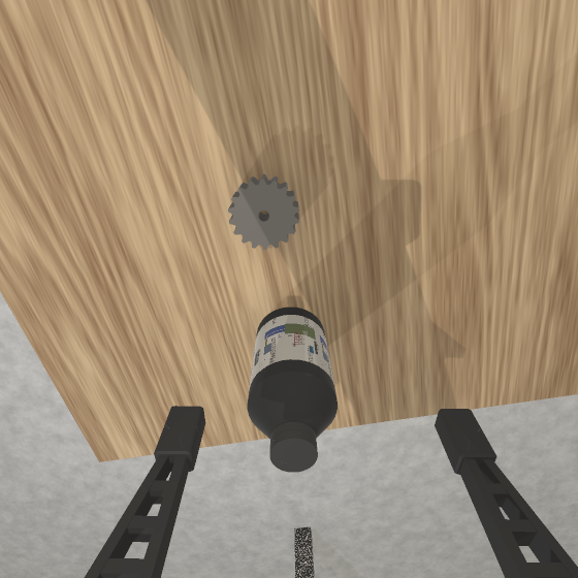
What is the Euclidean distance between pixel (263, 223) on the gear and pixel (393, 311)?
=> Around 14.9cm.
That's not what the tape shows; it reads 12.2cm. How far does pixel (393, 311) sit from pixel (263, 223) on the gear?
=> It comes to 12.2cm.
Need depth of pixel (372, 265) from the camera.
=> 25.9cm.
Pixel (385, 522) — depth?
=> That's 138.5cm.
